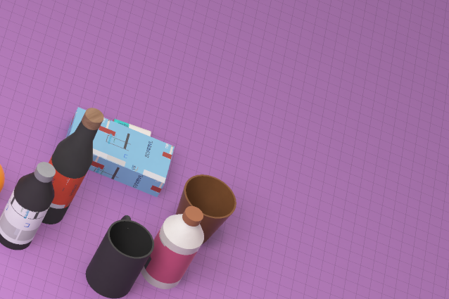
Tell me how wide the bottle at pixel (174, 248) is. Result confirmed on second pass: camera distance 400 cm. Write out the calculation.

Distance from the camera ≈ 400.0 cm (given)
Opposite edges: (156, 235), (193, 257)
Size in the image = √((193 − 156)² + (257 − 235)²) = 43 px
Focal length ≈ 2580 px
Actual size = distance from the camera × size in the image / focal length = 400.0 × 43 / 2580 = 6.7 cm
